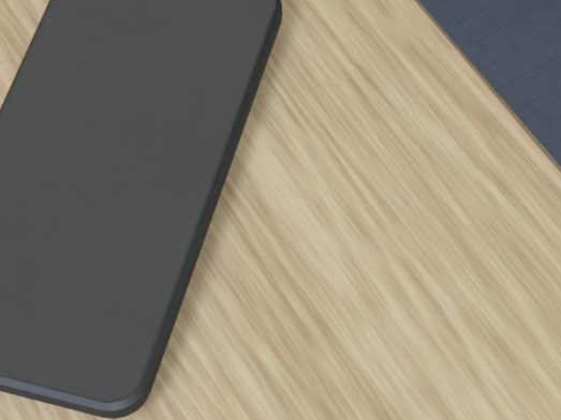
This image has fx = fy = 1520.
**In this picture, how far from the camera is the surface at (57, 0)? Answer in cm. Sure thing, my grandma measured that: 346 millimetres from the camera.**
34.6

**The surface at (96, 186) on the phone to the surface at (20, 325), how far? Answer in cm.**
3.5

